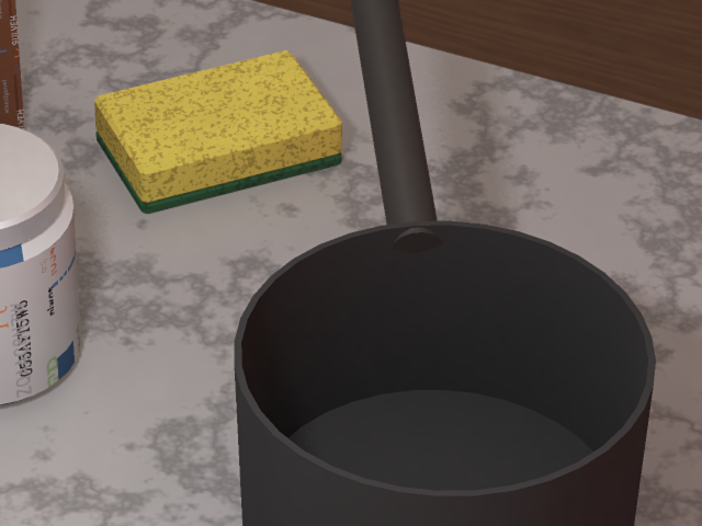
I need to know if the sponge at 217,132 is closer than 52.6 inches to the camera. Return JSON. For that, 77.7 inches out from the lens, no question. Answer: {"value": false}
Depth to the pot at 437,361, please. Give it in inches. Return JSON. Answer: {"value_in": 71.2}
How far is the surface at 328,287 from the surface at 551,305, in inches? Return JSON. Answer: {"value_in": 5.2}
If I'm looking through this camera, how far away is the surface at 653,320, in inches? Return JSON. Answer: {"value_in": 74.2}
